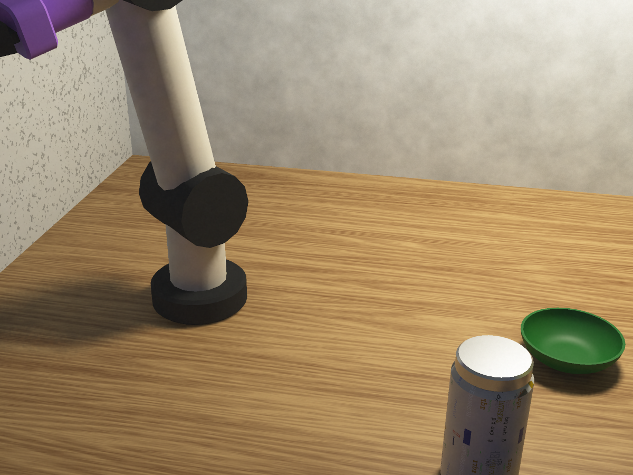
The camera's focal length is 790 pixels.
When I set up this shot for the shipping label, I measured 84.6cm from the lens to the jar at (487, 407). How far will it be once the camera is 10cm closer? 74.6cm
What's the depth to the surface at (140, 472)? About 95.5cm
